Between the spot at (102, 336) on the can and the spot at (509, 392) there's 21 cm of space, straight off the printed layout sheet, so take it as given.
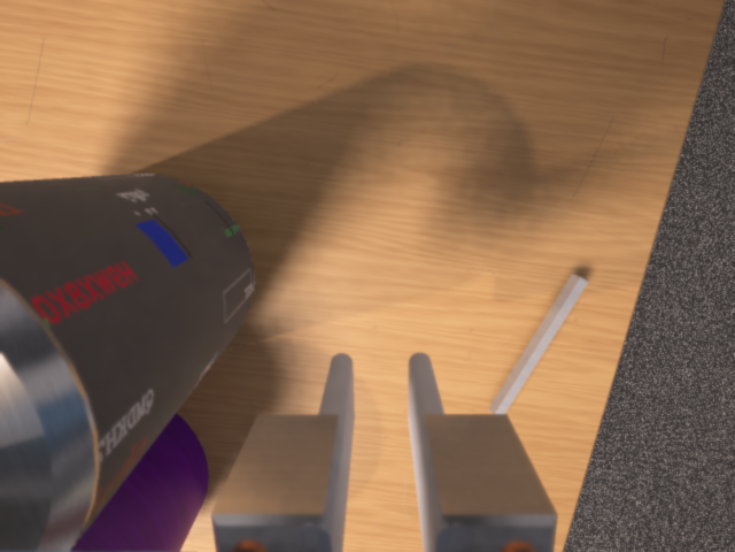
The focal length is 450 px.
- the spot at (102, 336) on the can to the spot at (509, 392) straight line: 21 cm
